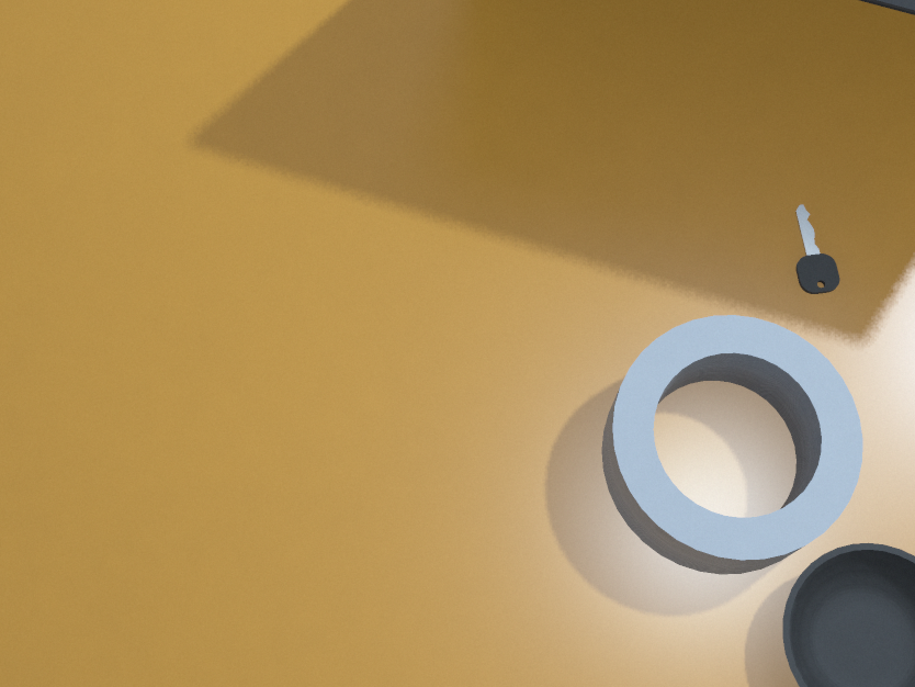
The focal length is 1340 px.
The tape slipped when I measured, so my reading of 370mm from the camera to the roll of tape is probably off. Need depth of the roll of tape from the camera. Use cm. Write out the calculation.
Physical size ~ 11.9 cm
Edge pixels: (621, 515), (836, 371)
Size in pixels = sqrt((836 - 621)**2 + (515 - 371)**2) = 259 px
Depth = focal length * physical size / size in pixels = 1340 * 11.9 / 259 = 61.6 cm
